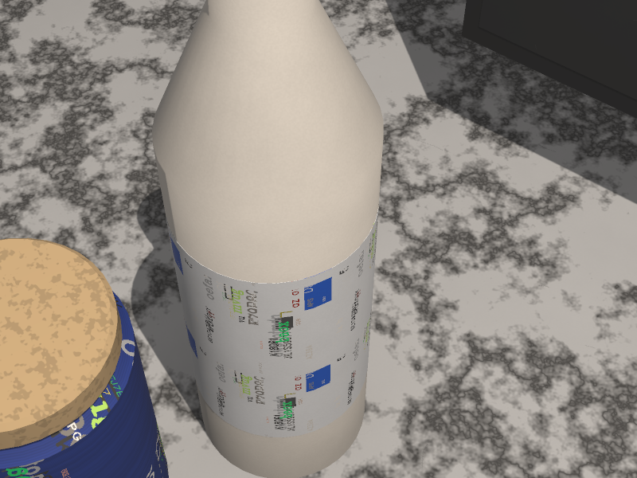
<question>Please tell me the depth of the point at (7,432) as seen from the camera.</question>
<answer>Somewhere near 339 mm.</answer>
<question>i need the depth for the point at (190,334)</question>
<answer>Close to 414 mm.</answer>
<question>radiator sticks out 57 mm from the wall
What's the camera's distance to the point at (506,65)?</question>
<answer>About 634 mm.</answer>
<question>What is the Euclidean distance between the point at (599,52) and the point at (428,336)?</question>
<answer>Close to 156 mm.</answer>
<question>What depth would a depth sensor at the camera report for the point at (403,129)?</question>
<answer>Roughly 602 mm.</answer>
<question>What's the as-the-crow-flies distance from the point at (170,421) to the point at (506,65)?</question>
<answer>About 300 mm, straight-line.</answer>
